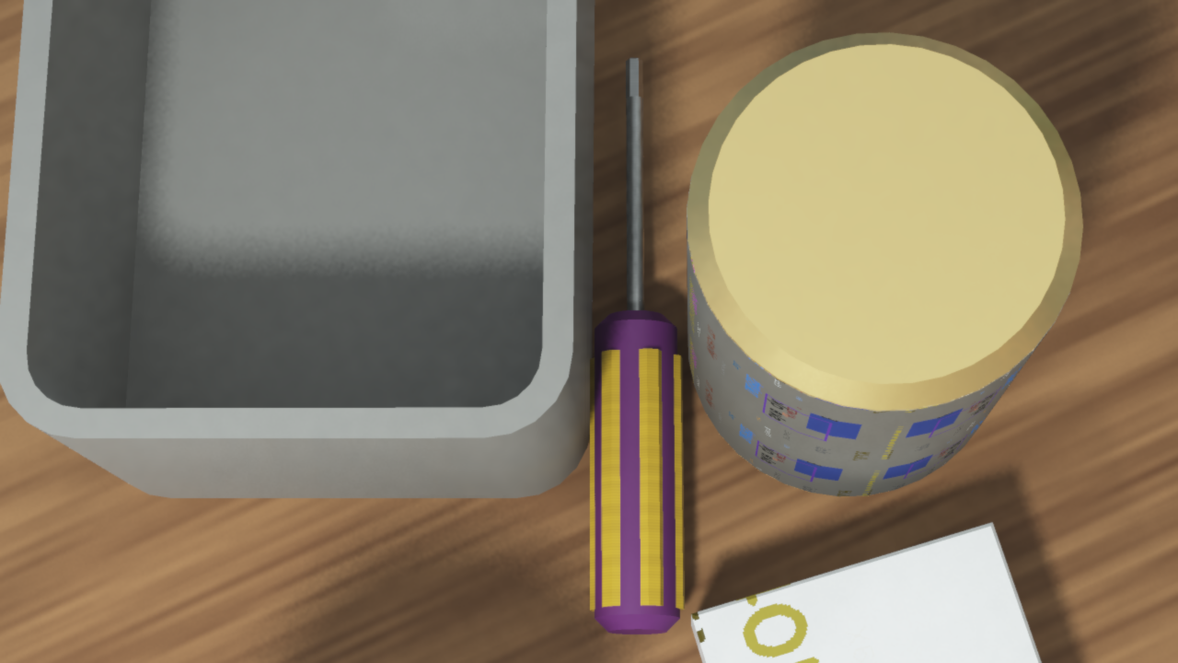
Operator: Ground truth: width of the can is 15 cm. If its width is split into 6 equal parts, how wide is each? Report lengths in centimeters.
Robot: 2.5 centimetres.
